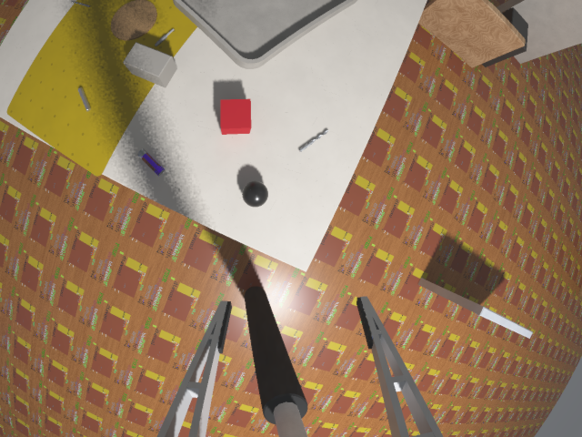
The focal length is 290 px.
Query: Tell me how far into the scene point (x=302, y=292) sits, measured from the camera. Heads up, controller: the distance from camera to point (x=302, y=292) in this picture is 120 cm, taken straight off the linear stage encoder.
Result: 120 cm
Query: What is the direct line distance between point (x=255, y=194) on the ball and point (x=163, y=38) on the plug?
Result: 31.7 cm
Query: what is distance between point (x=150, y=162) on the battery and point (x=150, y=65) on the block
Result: 15.1 cm
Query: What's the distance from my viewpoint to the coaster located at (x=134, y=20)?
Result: 39 cm
